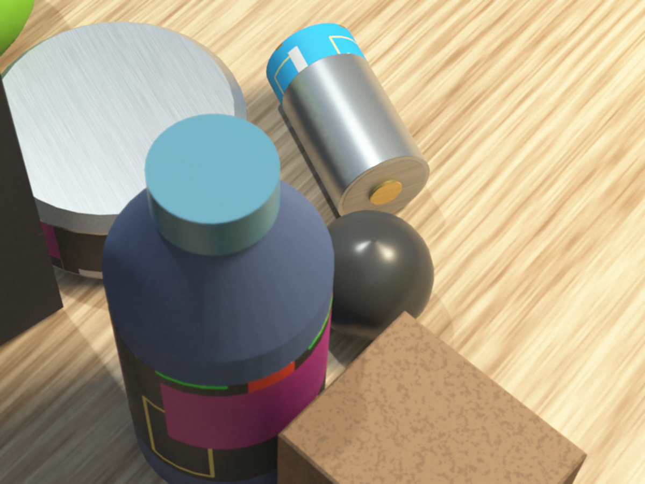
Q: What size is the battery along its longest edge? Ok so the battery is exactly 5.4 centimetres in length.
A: 5.4 centimetres
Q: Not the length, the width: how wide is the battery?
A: 2.5 centimetres
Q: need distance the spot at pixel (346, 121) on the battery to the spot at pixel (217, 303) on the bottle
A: 10.4 centimetres
